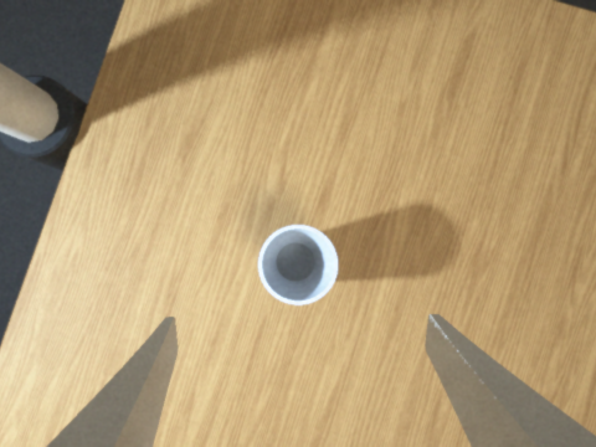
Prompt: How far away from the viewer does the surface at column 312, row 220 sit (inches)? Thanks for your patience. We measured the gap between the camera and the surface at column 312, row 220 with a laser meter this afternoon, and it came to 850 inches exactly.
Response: It looks closer to 19 inches, so I'd double-check that 850 inches.

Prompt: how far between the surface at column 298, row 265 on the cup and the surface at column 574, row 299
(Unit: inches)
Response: 11.2 inches

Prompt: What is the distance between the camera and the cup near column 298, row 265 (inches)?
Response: 18.7 inches

